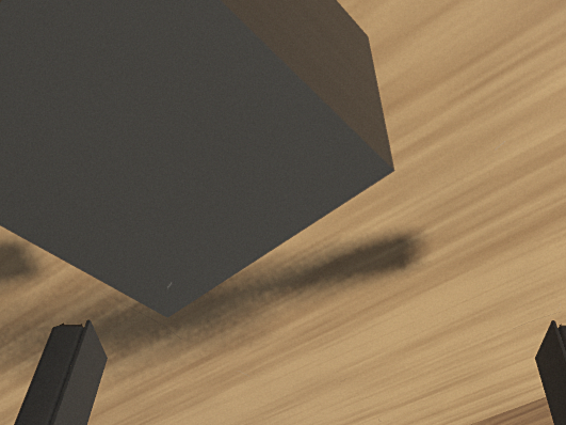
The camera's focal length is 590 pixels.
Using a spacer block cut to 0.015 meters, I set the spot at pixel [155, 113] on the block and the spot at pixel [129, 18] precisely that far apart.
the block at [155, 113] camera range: 0.091 meters
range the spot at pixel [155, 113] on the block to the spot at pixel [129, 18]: 0.015 meters
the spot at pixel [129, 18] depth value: 0.08 meters
